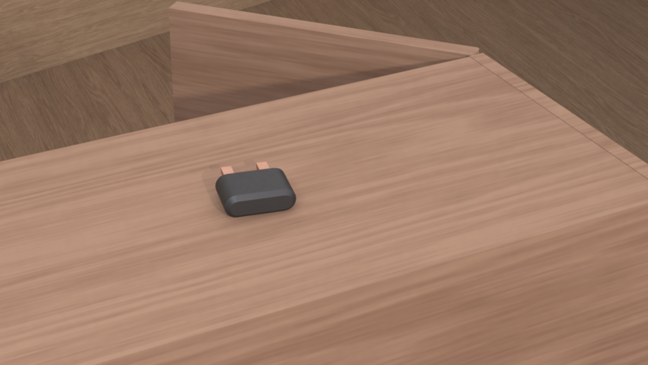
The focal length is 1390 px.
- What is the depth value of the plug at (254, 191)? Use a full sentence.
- The camera sees the plug at (254, 191) at a depth of 80.3 centimetres.
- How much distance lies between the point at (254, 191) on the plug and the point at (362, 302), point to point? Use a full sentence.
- The 3D distance between the point at (254, 191) on the plug and the point at (362, 302) comes to 10 centimetres.
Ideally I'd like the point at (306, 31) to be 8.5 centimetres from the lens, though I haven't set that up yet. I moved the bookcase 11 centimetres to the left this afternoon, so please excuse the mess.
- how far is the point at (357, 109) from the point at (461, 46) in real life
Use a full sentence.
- The vector from the point at (461, 46) to the point at (357, 109) has a length of 13 centimetres.
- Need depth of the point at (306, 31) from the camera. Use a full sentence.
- Relative to the camera, the point at (306, 31) sits at a depth of 104.6 centimetres.
